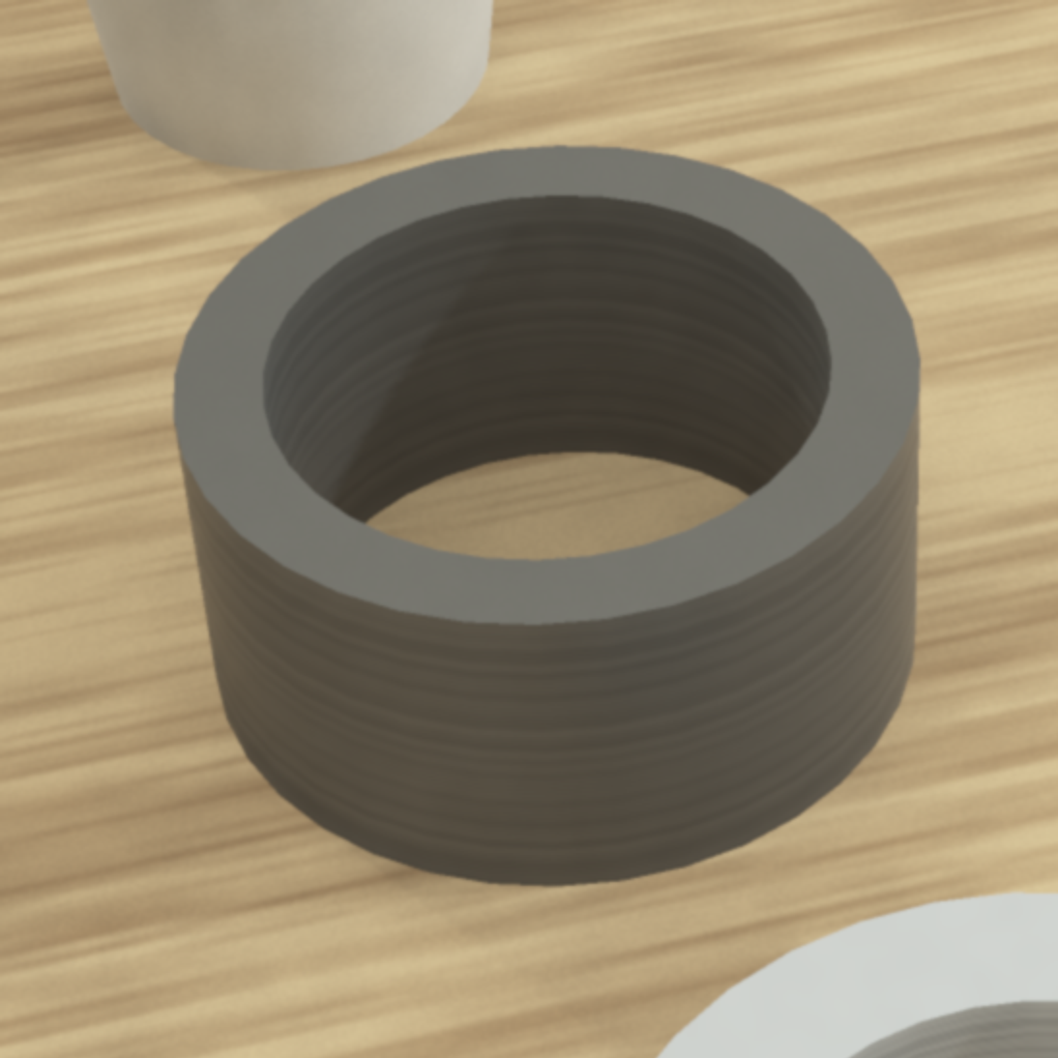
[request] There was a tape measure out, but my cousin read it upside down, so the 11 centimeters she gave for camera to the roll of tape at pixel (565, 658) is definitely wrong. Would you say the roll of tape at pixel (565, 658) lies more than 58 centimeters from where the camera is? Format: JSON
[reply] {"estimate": false}
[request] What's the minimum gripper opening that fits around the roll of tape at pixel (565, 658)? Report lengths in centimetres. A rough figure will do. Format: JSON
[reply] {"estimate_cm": 10}
